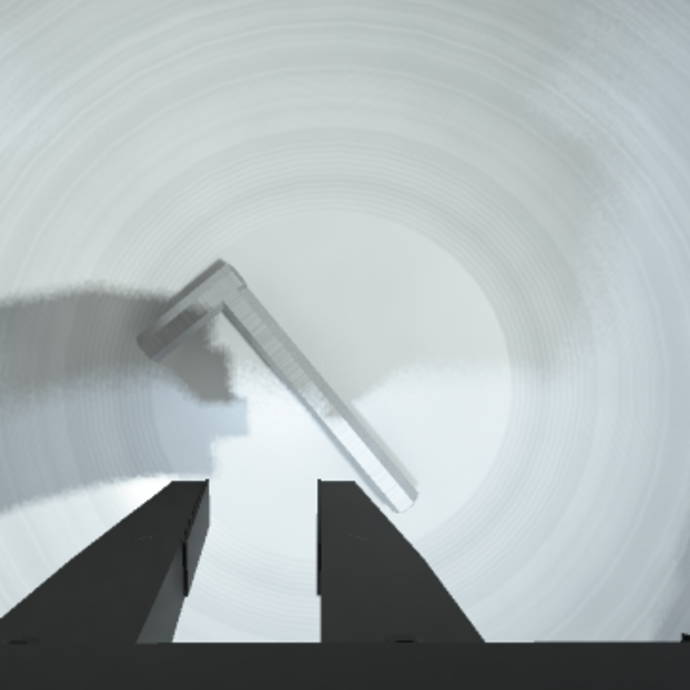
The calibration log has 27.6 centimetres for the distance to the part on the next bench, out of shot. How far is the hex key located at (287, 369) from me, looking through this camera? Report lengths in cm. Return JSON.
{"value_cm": 18.9}
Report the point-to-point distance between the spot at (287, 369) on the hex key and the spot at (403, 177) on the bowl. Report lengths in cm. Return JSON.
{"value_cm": 4.4}
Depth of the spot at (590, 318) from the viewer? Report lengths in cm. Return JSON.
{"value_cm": 19}
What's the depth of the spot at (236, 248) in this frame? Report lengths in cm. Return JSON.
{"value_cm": 19.1}
